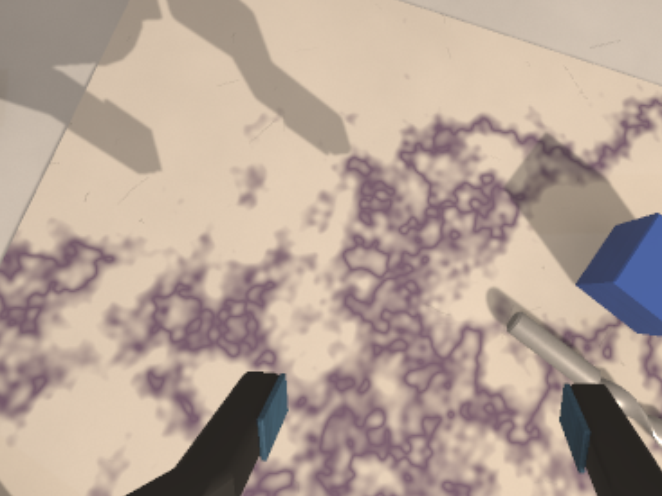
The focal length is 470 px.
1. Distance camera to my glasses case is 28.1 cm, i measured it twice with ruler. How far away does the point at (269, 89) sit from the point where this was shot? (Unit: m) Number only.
0.198
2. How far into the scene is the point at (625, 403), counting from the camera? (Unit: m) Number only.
0.165
